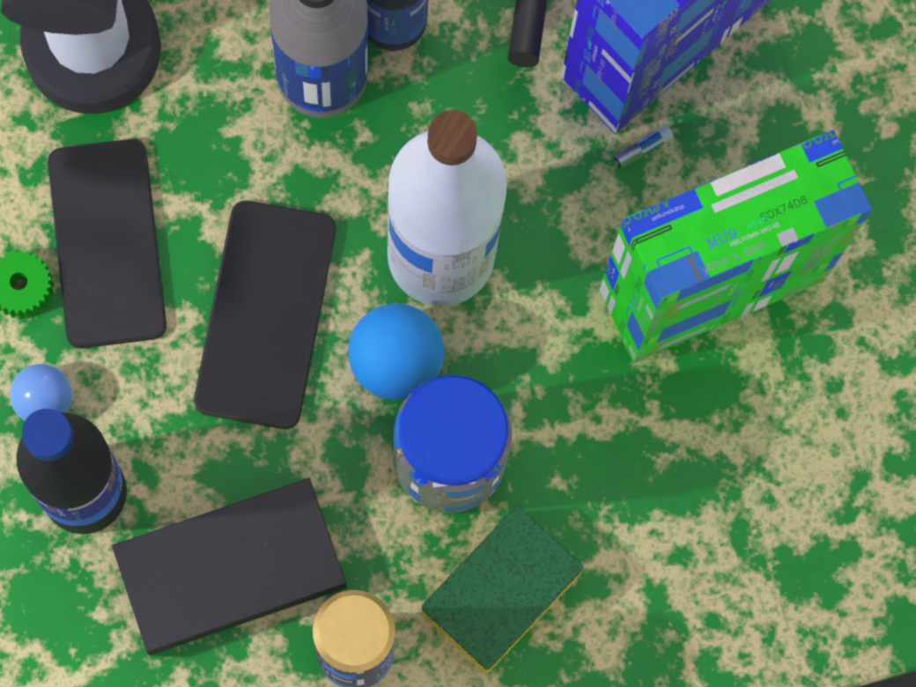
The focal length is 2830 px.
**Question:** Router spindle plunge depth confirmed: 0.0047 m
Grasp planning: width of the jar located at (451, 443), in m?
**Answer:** 0.08 m

